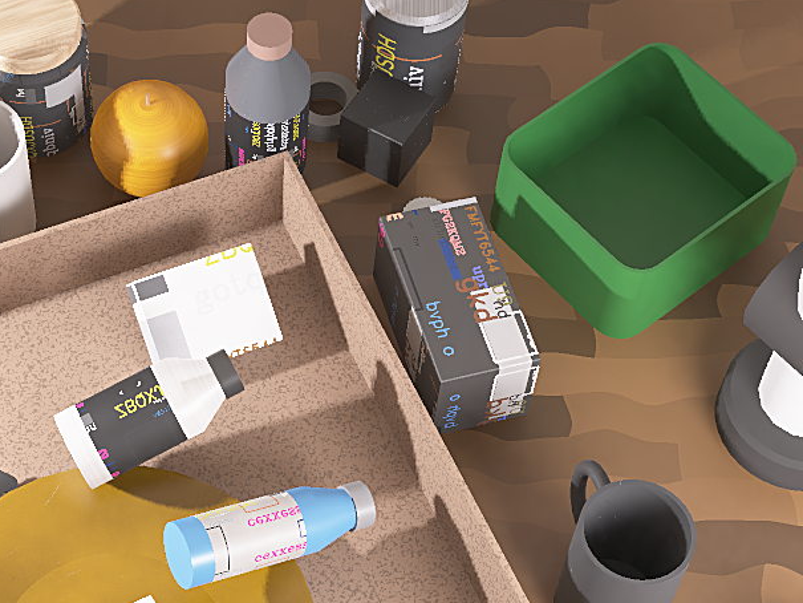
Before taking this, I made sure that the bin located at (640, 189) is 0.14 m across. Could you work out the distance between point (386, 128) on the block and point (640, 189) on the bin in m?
about 0.14 m

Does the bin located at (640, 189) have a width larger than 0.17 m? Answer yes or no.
no

